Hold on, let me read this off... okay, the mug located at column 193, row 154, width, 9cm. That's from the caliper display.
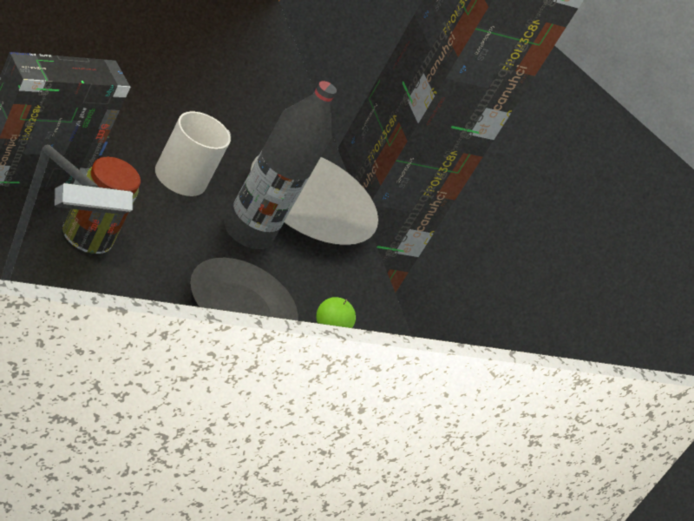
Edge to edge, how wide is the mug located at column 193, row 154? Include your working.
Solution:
Real size ≈ 9.0 cm (as stated)
No estimate is needed, so the answer is 9.0 cm.
